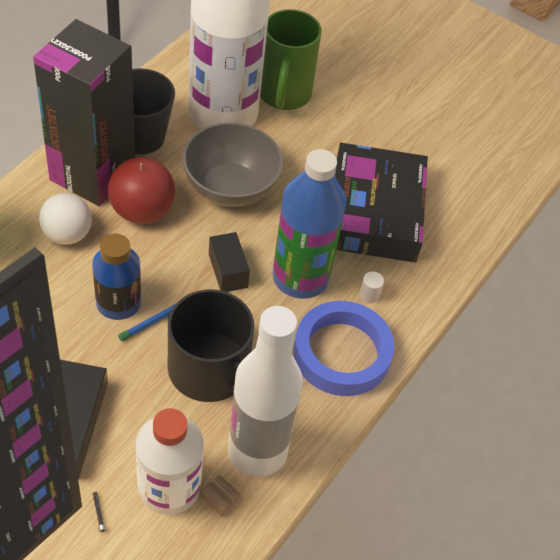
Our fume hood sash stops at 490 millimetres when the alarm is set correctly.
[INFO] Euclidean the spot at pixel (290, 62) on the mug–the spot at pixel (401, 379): 410 millimetres
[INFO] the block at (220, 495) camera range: 997 millimetres
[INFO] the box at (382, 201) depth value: 1200 millimetres
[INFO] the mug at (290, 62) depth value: 1253 millimetres
